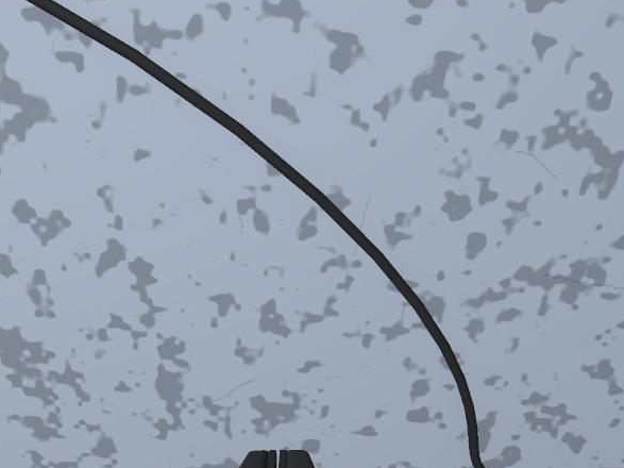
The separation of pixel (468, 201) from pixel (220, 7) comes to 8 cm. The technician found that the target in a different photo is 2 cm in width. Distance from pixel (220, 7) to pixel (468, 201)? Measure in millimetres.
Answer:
80mm
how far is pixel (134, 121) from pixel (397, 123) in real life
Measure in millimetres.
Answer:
67mm
